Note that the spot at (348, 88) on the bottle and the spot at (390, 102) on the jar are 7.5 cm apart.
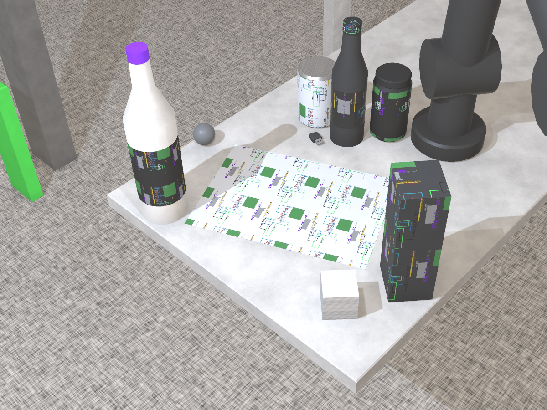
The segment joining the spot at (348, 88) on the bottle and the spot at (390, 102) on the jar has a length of 7.5 cm.
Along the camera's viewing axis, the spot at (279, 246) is 107.5 cm out.
